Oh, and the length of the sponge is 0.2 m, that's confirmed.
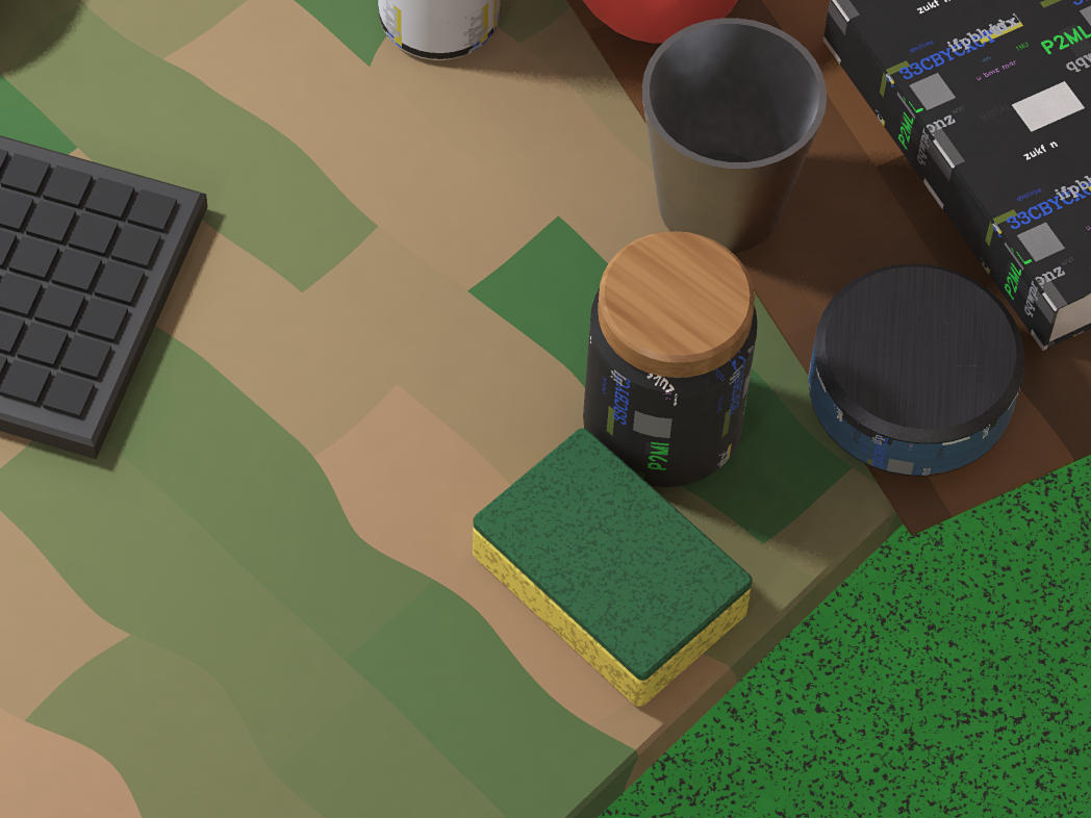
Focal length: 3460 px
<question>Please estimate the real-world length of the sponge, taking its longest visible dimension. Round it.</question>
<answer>The stated value is 0.2 m.</answer>
